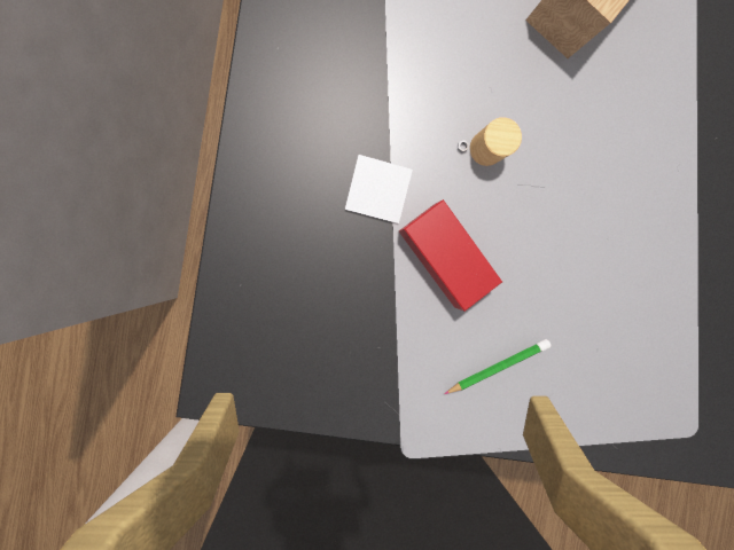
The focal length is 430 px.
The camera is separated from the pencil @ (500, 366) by 16.5 in.
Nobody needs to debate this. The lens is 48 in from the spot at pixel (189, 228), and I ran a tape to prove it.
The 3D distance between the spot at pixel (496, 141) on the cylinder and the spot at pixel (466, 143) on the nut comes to 1.6 in.
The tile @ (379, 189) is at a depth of 16.2 in.
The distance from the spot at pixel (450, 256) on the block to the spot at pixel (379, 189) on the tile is 3.6 in.
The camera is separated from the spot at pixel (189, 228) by 48 in.
